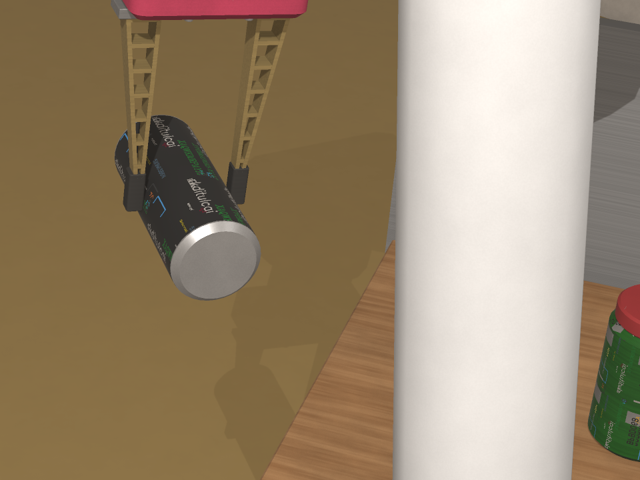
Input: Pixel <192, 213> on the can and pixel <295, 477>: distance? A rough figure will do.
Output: 36 centimetres
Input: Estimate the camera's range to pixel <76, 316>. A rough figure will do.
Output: 254 centimetres
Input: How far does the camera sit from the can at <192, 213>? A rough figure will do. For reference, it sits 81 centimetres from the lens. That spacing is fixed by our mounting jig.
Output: 81 centimetres
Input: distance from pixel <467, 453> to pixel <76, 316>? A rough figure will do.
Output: 197 centimetres
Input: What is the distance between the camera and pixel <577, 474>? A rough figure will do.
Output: 114 centimetres
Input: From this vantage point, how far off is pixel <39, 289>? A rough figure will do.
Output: 260 centimetres
